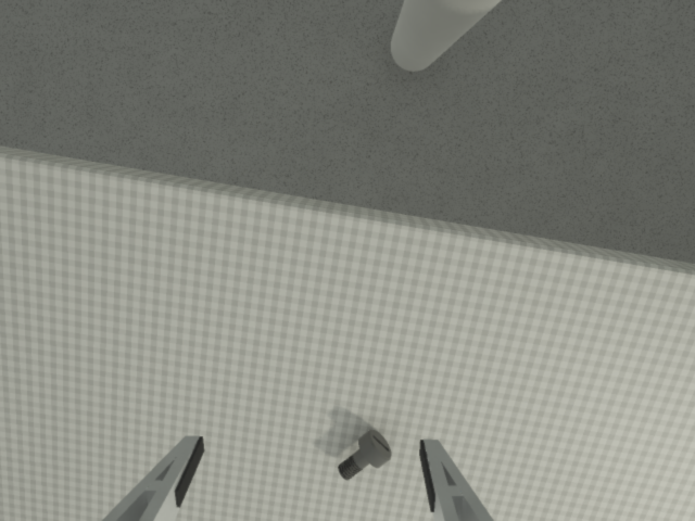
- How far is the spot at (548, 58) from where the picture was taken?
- The range from the camera to the spot at (548, 58) is 87 centimetres.
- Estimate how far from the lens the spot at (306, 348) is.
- The camera sees the spot at (306, 348) at a depth of 30.2 centimetres.
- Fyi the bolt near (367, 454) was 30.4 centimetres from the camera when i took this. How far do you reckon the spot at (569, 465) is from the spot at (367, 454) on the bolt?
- The 3D distance between the spot at (367, 454) on the bolt and the spot at (569, 465) comes to 14.5 centimetres.
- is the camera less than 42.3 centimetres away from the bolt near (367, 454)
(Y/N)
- Y
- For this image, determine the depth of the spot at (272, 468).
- The depth of the spot at (272, 468) is 33.6 centimetres.
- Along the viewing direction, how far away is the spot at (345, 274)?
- The distance between the lens and the spot at (345, 274) is 29.3 centimetres.
